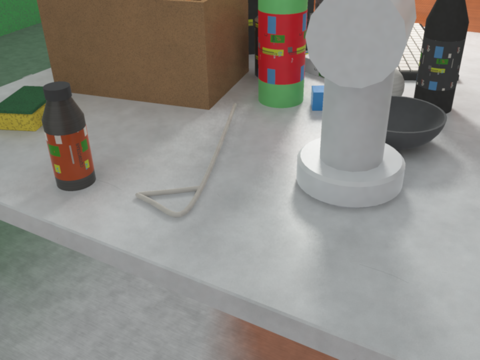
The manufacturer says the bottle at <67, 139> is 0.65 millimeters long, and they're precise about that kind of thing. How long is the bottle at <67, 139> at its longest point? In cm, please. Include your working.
0.65 millimeters can't be right, so I'll go by the picture.
Depth ~ 61.9 cm
Opposite edges: (54, 82), (79, 190)
Apparent span = sqrt((79 - 54)**2 + (190 - 82)**2) = 111 px
Focal length ~ 520 px
True span = depth * apparent span / focal length = 61.9 * 111 / 520 = 13.2 cm
